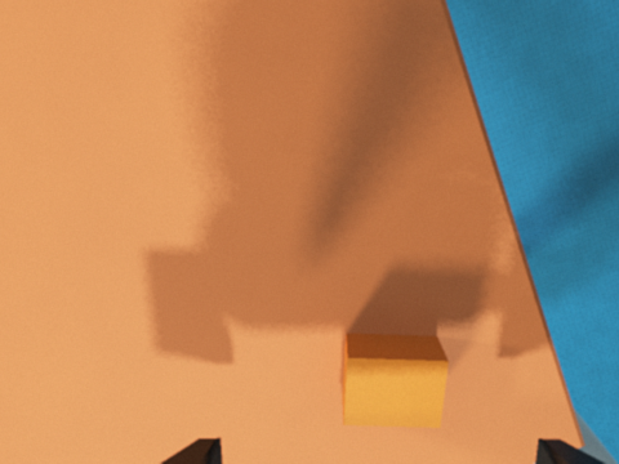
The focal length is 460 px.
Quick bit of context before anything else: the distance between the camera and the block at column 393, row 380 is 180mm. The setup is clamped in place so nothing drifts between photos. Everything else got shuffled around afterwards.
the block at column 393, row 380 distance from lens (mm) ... 180
